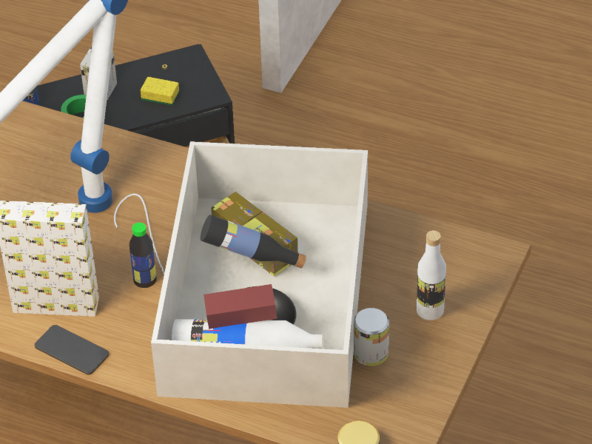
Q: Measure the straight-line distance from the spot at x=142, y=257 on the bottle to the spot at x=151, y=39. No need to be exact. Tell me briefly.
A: 2.1 metres
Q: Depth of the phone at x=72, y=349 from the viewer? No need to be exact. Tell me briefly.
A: Maybe 4 metres.
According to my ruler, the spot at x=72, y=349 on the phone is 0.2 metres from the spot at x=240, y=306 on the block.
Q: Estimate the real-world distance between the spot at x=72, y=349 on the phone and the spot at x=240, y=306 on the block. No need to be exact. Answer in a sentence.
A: The answer is 0.2 metres.
